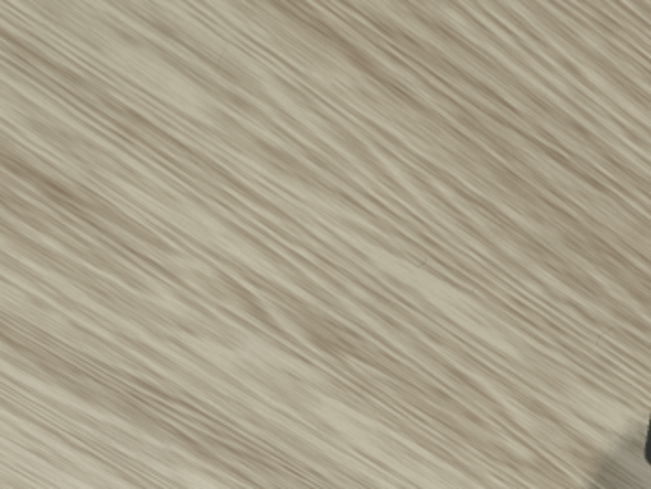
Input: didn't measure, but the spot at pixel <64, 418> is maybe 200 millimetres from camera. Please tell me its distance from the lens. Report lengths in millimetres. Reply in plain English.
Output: The spot at pixel <64, 418> has a depth from the camera of 245 millimetres.
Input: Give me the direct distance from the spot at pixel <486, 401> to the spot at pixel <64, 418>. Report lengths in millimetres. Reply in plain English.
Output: In the real scene, the spot at pixel <486, 401> and the spot at pixel <64, 418> are separated by 107 millimetres, point to point.
